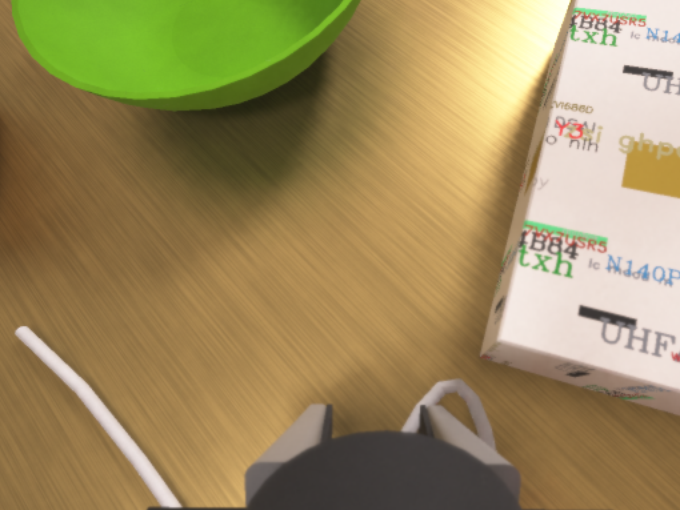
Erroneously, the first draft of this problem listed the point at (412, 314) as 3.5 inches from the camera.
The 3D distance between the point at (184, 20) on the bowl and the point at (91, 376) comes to 7.6 inches.
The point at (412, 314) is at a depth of 6.8 inches.
